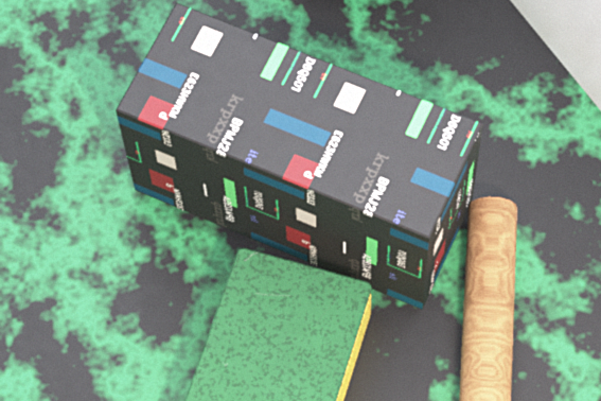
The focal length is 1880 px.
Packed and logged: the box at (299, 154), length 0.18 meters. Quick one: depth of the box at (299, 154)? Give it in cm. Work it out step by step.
True size = 18.0 cm (as stated)
Opposite edges: (131, 83), (462, 220)
Size in the image = √((462 - 131)² + (220 - 83)²) = 358 px
Depth = focal length · true size / size in the image = 1880 · 18.0 / 358 = 94.5 cm
